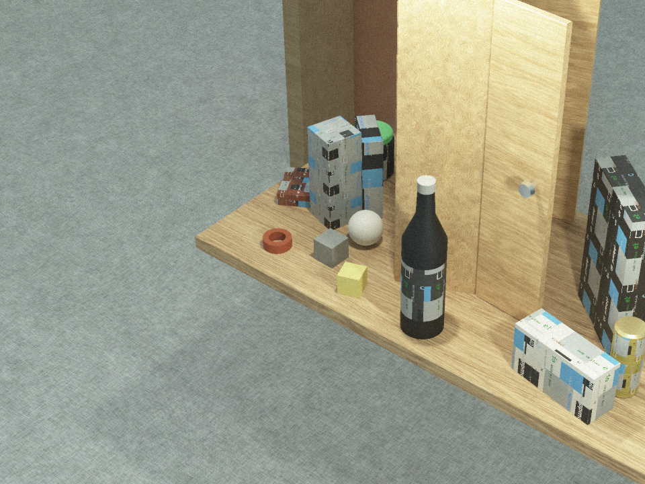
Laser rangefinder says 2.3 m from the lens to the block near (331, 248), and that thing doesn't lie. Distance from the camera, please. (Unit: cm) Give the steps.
Distance from the camera: about 230.0 cm (from the question)
Answer: 230.0 cm
